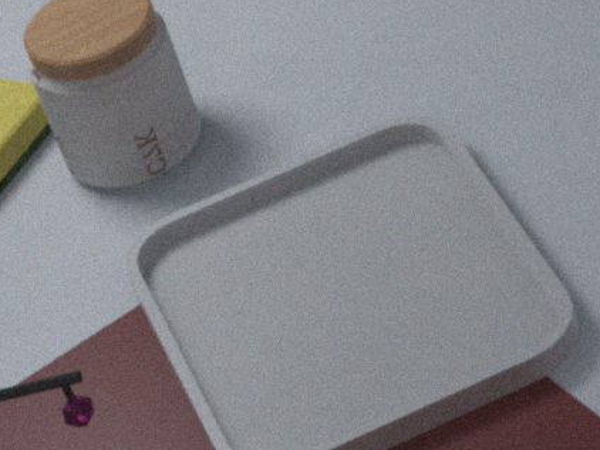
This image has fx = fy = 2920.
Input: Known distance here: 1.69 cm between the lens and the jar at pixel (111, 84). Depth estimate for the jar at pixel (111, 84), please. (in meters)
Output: 1.69 cm can't be right. It looks like about 1.69 meters.
